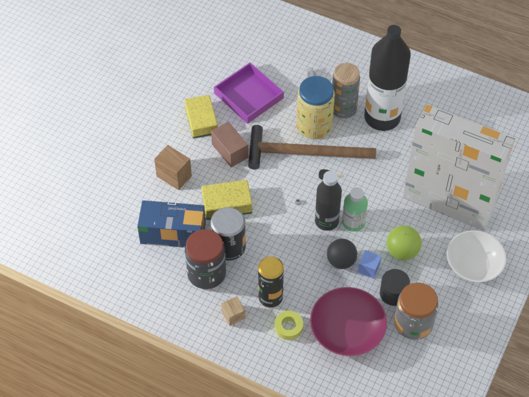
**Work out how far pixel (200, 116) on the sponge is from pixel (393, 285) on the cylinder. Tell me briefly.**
Between pixel (200, 116) on the sponge and pixel (393, 285) on the cylinder, the distance is 63 cm.

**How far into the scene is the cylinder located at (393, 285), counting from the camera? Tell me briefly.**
Measured from the camera, the cylinder located at (393, 285) is 250 cm away.

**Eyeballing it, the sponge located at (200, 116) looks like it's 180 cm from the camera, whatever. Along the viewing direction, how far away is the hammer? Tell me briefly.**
Along the camera's viewing axis, the hammer is 274 cm out.

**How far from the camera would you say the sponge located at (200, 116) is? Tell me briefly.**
The camera is separated from the sponge located at (200, 116) by 277 cm.

